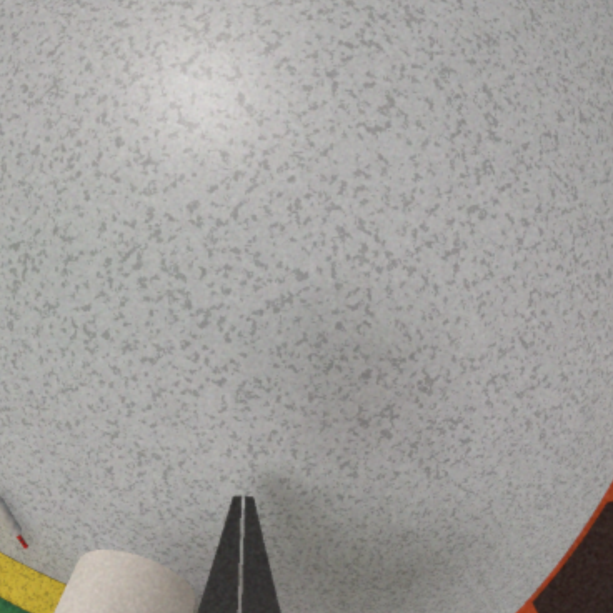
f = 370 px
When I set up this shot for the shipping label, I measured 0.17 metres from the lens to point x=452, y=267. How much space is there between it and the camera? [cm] The stated value is 17 cm.
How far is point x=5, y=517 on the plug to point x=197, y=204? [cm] 26.5 cm
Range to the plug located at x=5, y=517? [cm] The camera is 17.2 cm from the plug located at x=5, y=517.
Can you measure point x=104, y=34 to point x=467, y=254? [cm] It comes to 20.6 cm.
